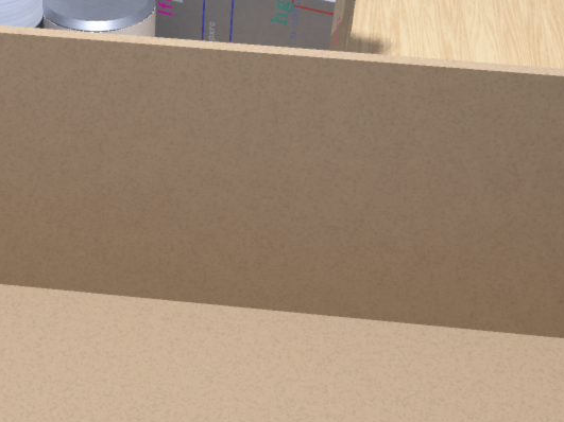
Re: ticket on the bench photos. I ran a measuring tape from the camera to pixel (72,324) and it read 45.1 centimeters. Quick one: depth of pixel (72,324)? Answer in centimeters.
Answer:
45.1 centimeters
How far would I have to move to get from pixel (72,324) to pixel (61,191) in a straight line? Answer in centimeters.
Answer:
5.6 centimeters
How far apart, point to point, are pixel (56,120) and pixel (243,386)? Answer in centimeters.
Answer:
12.4 centimeters
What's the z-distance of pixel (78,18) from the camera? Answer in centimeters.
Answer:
49 centimeters
